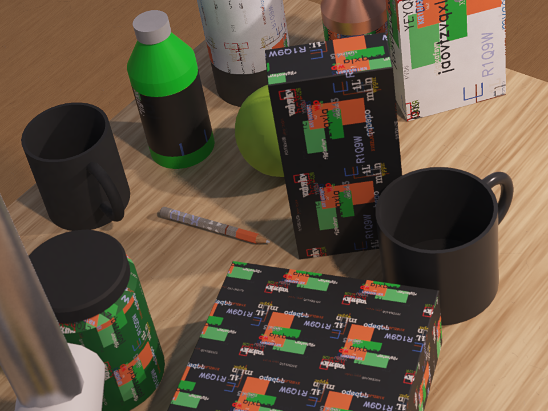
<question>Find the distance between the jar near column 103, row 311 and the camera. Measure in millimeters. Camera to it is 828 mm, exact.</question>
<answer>828</answer>
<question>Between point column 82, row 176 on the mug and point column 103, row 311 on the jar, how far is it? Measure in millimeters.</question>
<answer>204</answer>
